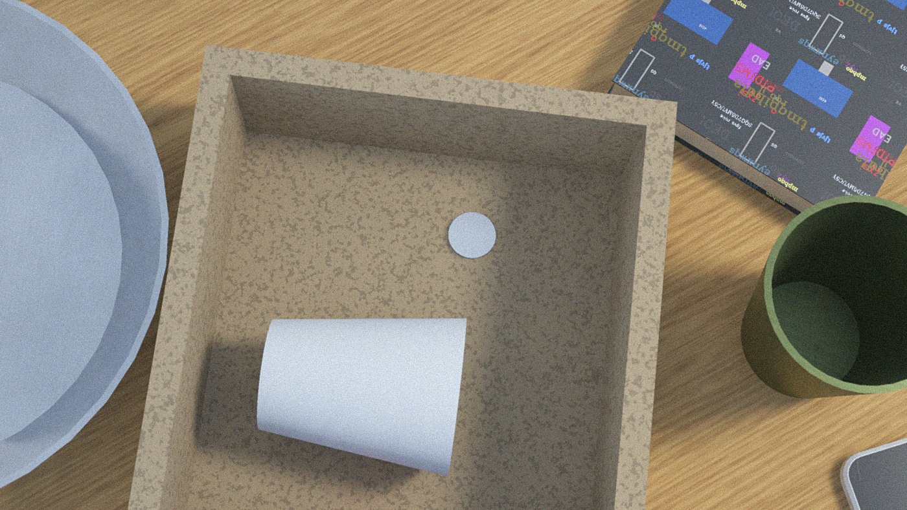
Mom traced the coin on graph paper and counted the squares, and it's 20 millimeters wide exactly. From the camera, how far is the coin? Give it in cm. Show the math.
Actual span ≈ 2.0 cm (given)
Edge pixels: (455, 218), (488, 252)
Span in pixels = √((488 - 455)² + (252 - 218)²) = 47 px
Focal length ≈ 1460 px
Distance from the camera = focal length × actual span / span in pixels = 1460 × 2.0 / 47 = 62.1 cm
